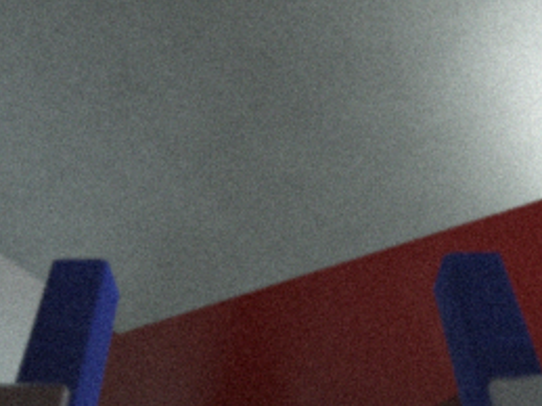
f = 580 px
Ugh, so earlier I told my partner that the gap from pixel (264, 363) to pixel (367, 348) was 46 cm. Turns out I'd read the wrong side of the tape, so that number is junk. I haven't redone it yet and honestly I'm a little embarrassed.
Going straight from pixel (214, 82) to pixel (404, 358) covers 218.4 cm.
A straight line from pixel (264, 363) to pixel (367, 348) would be 40.7 cm long.
